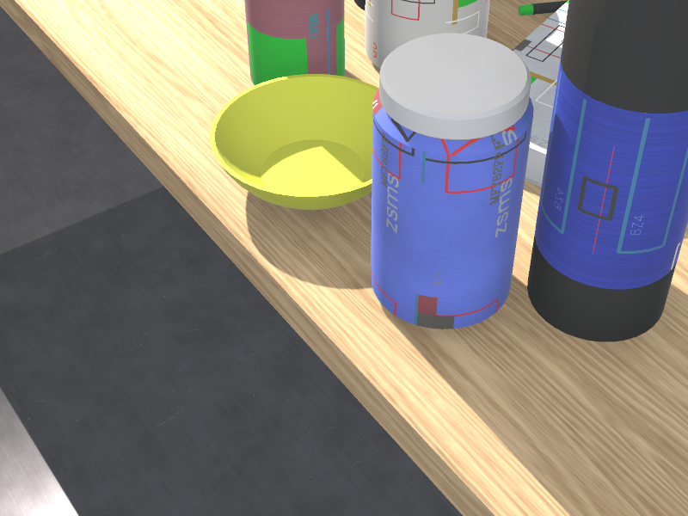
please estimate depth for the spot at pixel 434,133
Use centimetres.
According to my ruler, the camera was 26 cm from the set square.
50.7
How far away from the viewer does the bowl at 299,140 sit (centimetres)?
71.4
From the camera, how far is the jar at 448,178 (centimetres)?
51.9
